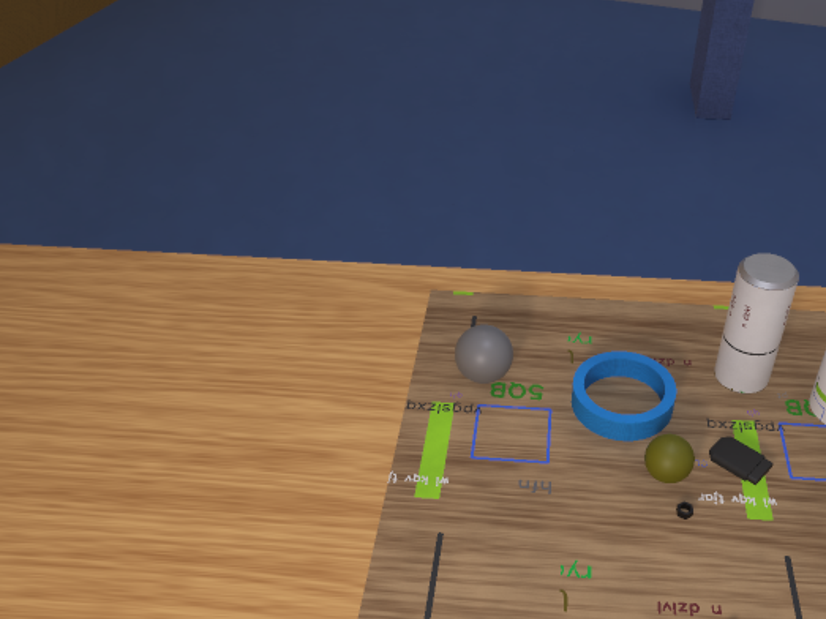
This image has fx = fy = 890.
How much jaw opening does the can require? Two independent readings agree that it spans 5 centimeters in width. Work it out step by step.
True size = 5.0 cm (given)
So the width is 5.0 cm.
